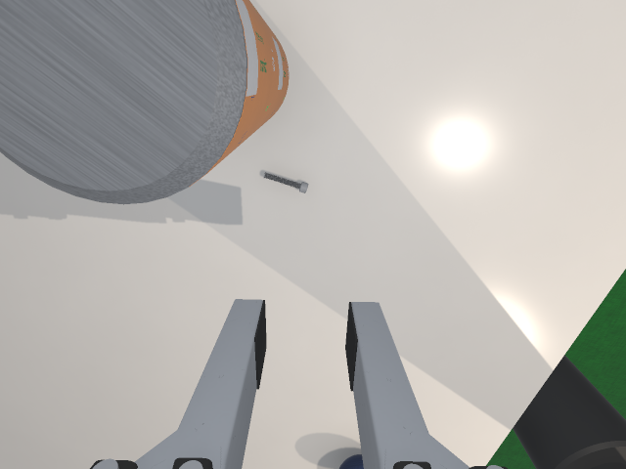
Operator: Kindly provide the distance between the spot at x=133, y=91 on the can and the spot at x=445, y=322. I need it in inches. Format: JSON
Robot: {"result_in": 9.5}
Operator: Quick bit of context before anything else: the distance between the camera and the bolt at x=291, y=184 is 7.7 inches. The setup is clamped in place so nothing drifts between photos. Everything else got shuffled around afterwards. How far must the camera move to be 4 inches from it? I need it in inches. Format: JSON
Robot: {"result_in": 3.7}
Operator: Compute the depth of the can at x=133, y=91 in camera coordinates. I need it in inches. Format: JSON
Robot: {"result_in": 2.2}
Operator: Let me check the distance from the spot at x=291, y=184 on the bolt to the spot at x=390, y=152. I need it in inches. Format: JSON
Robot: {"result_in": 2.3}
